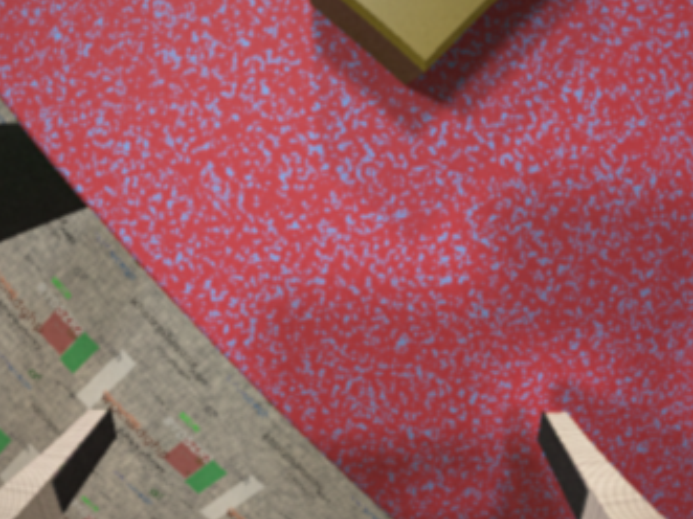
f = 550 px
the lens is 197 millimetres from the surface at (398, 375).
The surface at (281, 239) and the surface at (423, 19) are 89 millimetres apart.
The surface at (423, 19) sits 124 millimetres from the camera.
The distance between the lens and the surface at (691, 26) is 166 millimetres.
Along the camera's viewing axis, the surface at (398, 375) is 197 millimetres out.
